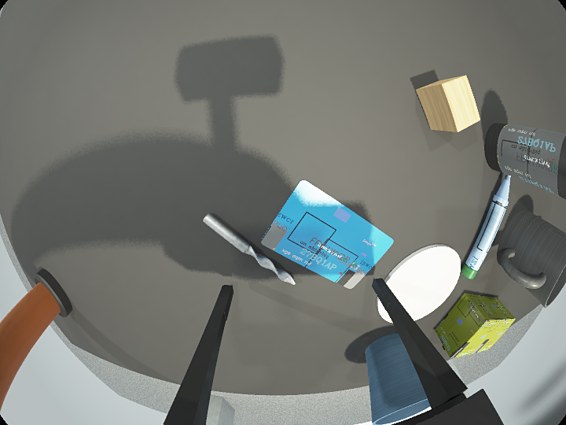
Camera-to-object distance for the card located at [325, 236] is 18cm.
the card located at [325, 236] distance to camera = 18cm.
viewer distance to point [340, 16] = 11cm.
